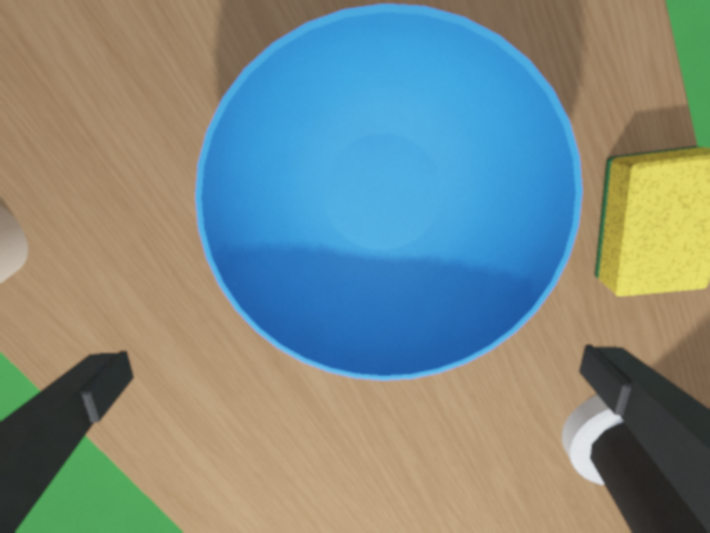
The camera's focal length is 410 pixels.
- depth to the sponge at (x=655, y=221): 242 mm
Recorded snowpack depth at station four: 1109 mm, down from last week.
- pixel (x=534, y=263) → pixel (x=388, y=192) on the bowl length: 101 mm
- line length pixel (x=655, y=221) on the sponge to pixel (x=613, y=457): 181 mm
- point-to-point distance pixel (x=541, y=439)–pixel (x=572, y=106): 272 mm
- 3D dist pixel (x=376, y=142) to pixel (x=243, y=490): 352 mm
